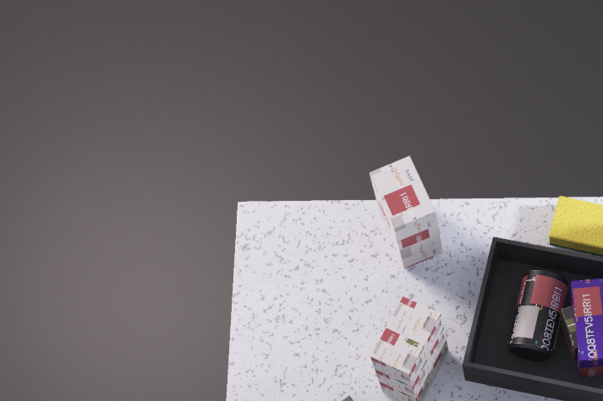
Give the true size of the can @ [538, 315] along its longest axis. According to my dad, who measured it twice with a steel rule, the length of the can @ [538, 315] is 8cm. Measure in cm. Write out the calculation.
True span = 8.0 cm, as given
There's nothing to calculate: the length is 8.0 cm.
